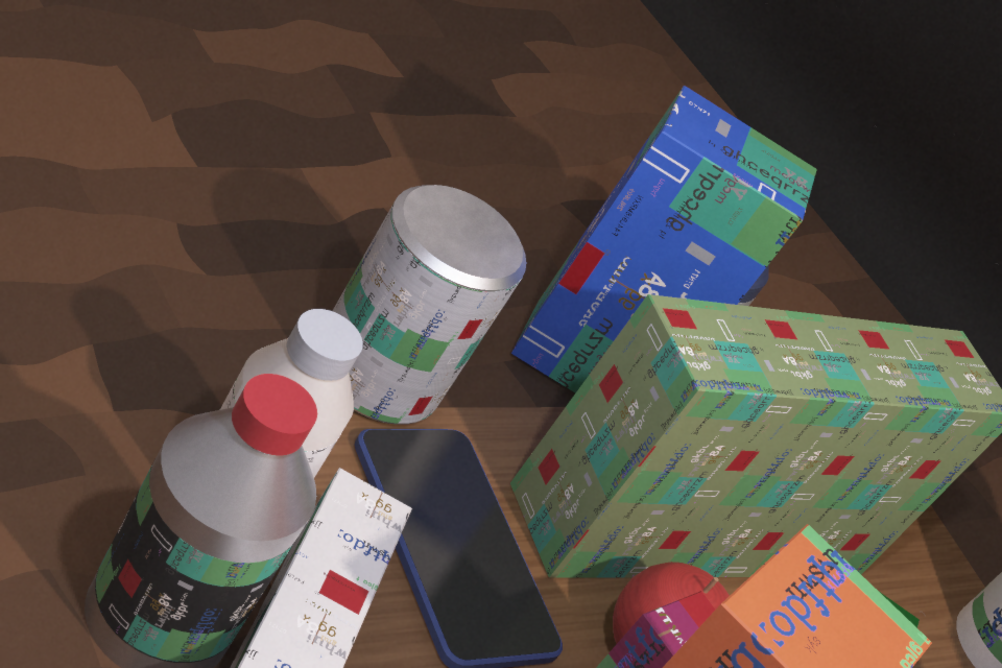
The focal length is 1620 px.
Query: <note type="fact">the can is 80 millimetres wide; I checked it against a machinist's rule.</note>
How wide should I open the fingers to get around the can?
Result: 80 millimetres
